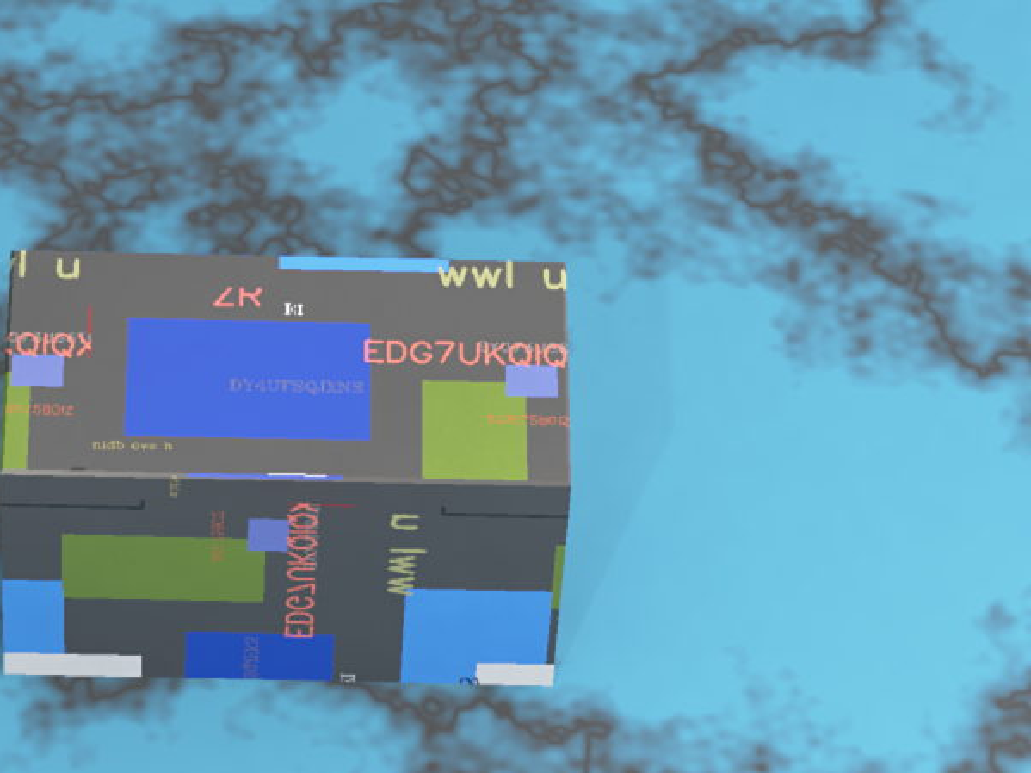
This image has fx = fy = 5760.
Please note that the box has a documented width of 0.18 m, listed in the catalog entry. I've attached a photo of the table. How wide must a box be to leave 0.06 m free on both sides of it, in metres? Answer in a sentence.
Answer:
Going by the figure you gave, it's 0.3 m.
